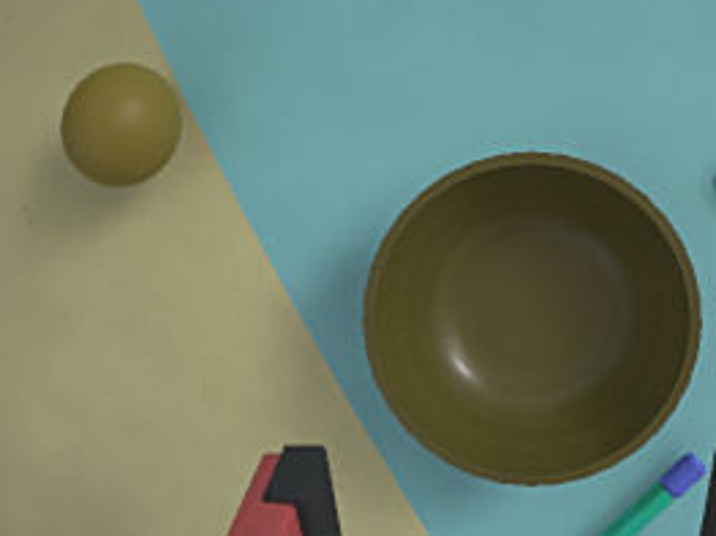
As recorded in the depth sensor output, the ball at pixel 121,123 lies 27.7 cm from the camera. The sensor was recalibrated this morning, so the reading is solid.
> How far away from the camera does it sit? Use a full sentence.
The ball at pixel 121,123 has a depth from the camera of 27.7 cm.
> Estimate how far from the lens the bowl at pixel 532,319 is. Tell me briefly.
The bowl at pixel 532,319 sits 28.6 cm from the camera.
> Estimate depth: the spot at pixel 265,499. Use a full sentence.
The range from the camera to the spot at pixel 265,499 is 16.1 cm.
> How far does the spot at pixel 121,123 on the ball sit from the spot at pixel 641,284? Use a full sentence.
As the crow flies, the spot at pixel 121,123 on the ball to the spot at pixel 641,284 is 20.4 cm.
